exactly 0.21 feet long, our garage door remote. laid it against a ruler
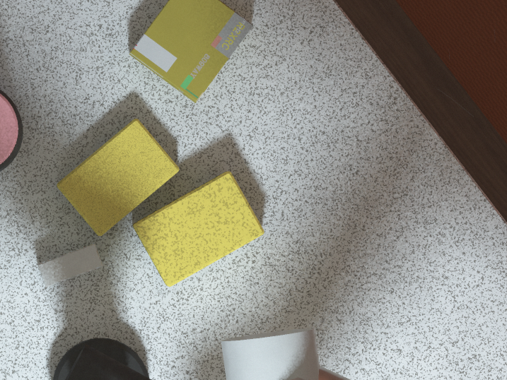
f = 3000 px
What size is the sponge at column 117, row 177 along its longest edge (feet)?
0.3 feet
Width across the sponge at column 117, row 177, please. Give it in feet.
0.2 feet
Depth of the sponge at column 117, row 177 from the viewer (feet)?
8.7 feet
